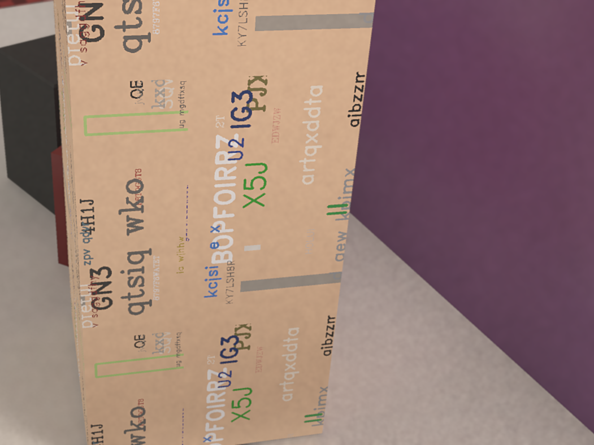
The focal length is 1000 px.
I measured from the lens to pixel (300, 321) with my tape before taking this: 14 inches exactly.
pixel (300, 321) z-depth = 14 inches
